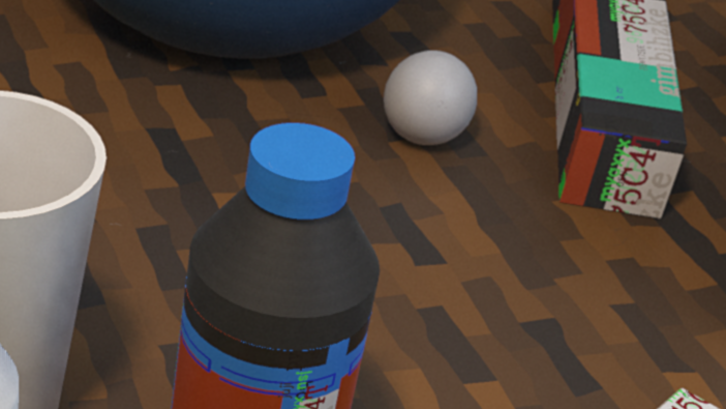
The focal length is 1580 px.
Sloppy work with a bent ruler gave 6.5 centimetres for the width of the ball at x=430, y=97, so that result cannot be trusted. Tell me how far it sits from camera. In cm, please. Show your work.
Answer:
Physical size ≈ 3.9 cm
Edge pixels: (384, 97), (476, 97)
Apparent size = 476 - 384 = 92 px
Distance from the camera = focal length * physical size / apparent size = 1580 * 3.9 / 92 = 67.0 cm
